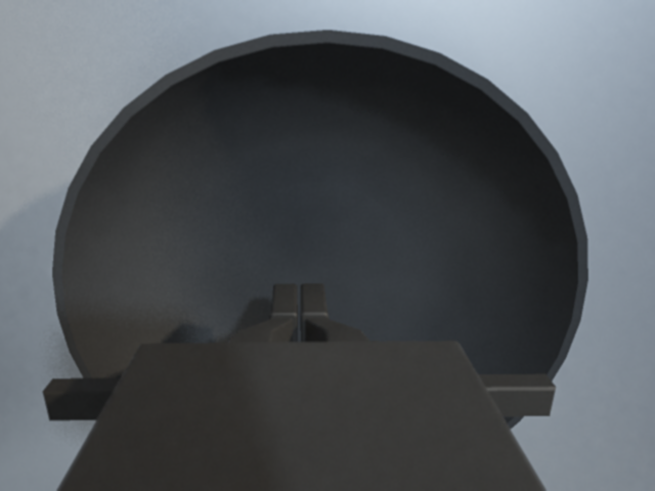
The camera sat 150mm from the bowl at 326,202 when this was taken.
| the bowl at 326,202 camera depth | 150mm |
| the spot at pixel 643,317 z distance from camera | 177mm |
